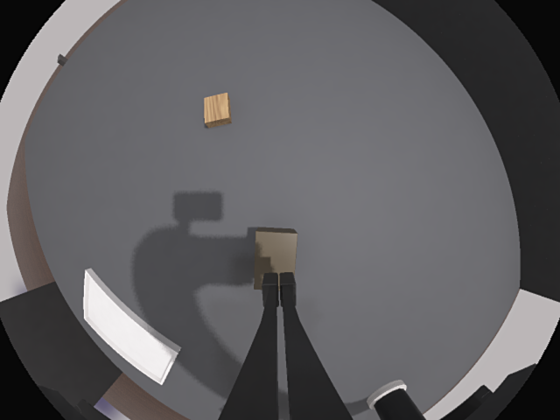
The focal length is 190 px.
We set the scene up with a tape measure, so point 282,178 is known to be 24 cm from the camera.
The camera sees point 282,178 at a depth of 24 cm.
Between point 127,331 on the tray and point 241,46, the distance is 58 cm.
